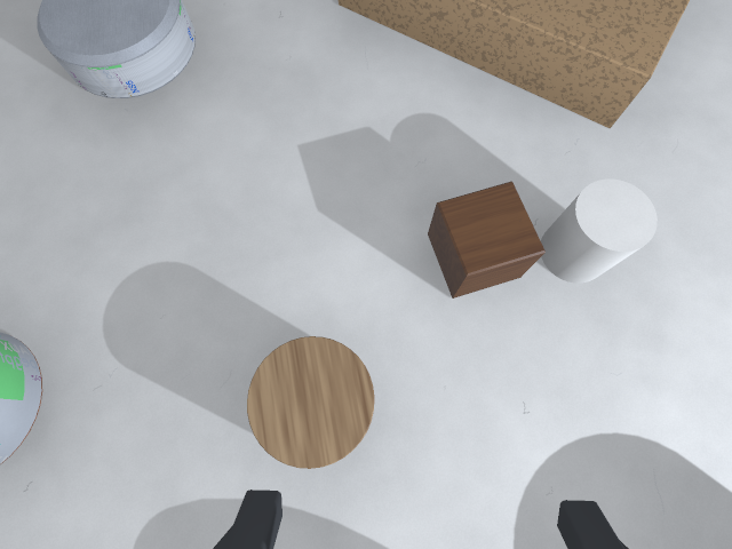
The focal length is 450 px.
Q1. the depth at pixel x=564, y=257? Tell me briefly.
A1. Somewhere near 232 mm.

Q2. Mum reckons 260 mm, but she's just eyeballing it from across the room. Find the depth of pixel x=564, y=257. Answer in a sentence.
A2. Pixel x=564, y=257 sits about 232 mm away.

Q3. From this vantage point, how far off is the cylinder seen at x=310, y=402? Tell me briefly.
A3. 191 mm, roughly.

